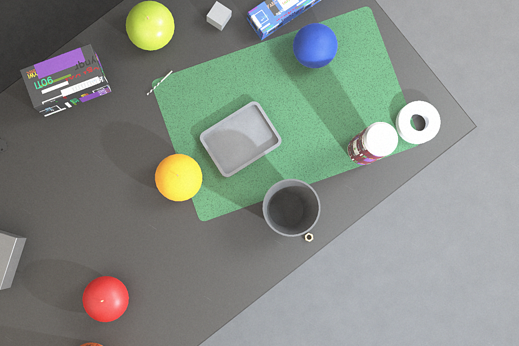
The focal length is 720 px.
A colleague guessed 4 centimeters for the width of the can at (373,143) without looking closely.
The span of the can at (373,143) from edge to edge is 5 centimeters.
